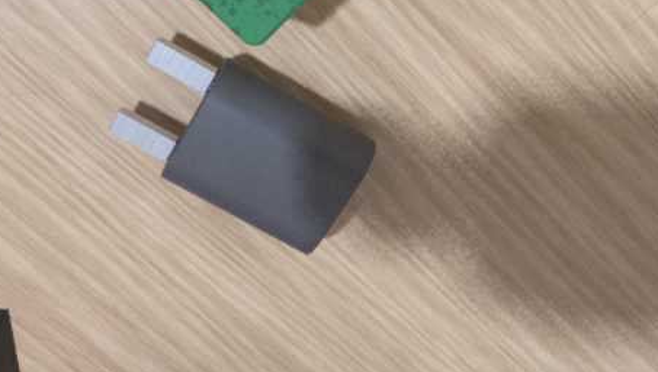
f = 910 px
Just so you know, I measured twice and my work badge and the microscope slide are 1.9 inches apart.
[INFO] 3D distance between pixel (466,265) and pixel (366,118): 2.1 inches
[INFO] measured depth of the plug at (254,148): 9 inches
